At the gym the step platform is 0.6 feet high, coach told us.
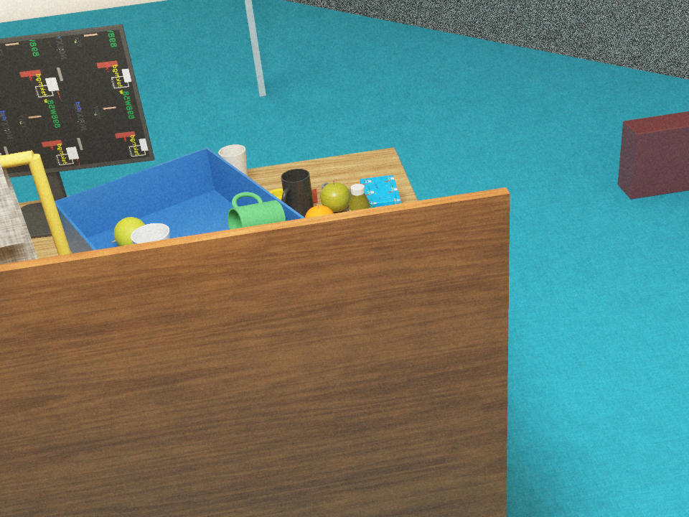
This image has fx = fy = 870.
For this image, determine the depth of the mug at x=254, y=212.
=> 5.9 feet
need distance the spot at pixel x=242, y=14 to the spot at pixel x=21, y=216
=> 14 feet
